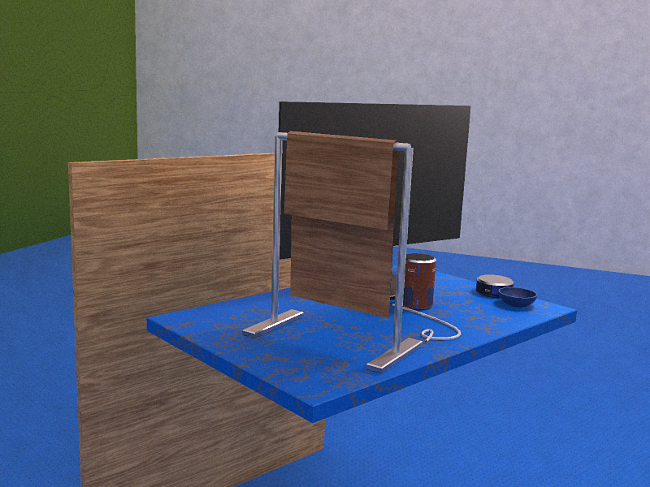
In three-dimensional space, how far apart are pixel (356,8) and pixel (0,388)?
The distance is about 3.53 m.
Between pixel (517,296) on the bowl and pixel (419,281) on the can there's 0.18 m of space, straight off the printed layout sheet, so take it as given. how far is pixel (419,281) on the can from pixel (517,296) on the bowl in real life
0.18 m, going by the figure you gave.
